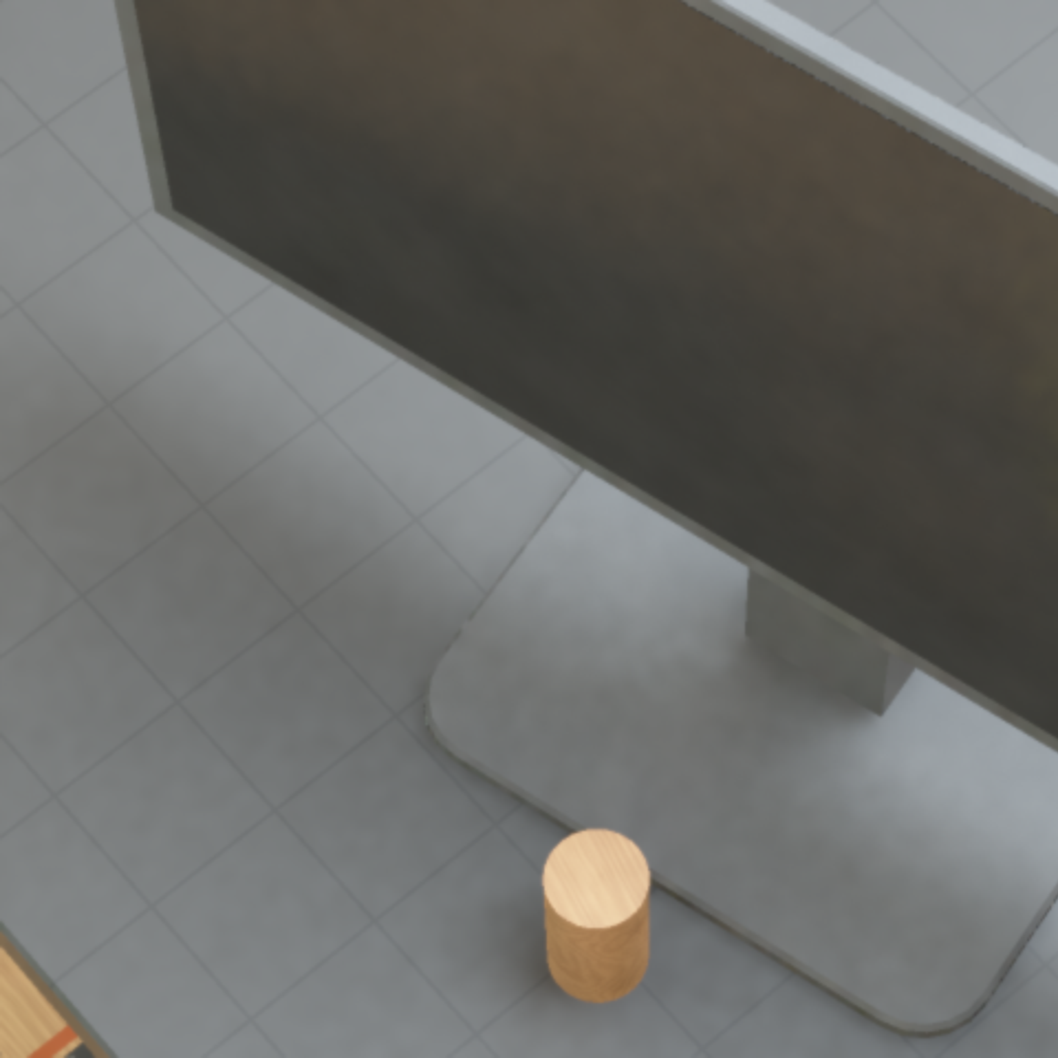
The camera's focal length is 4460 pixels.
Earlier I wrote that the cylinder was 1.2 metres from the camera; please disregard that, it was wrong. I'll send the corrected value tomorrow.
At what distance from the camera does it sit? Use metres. 1.41
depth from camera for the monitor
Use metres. 1.32
